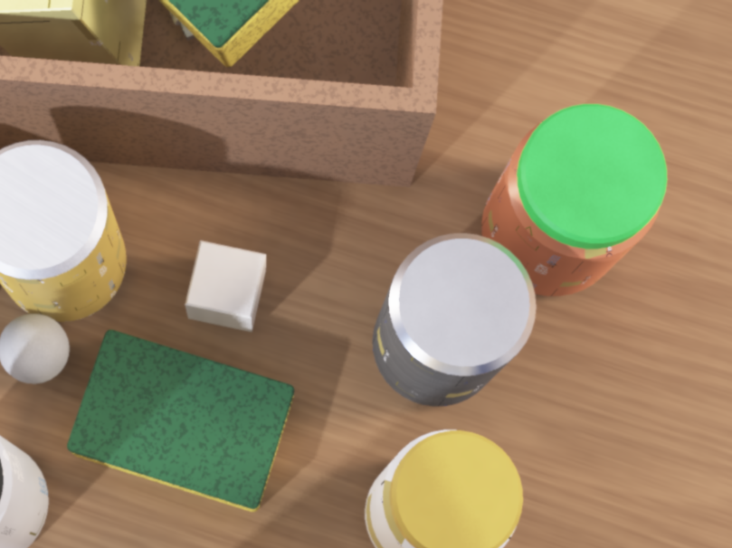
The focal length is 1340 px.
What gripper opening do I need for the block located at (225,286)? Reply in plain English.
Close to 3.9 centimetres.

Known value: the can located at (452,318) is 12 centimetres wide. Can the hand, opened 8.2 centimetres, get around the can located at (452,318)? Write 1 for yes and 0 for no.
0

